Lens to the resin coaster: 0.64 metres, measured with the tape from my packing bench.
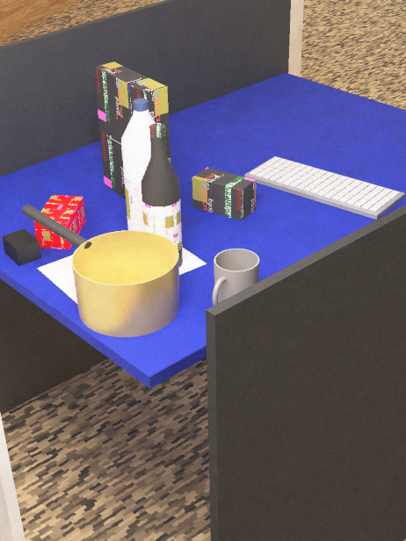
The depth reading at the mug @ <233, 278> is 1.61 metres.
